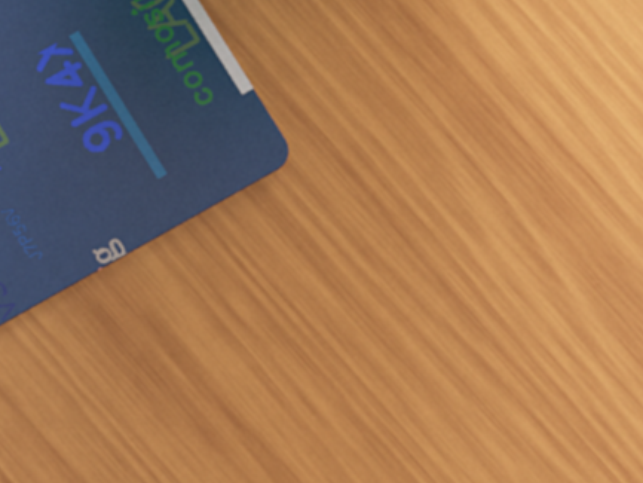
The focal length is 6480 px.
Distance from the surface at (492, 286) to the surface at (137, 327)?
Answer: 5.2 centimeters
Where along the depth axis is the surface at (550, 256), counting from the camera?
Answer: 95.3 centimeters
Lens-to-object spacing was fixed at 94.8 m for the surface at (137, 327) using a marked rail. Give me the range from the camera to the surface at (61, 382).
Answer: 94.5 centimeters
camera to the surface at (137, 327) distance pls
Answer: I think there's been a mix-up: it looks like 94.8 centimeters, not 94.8 m.
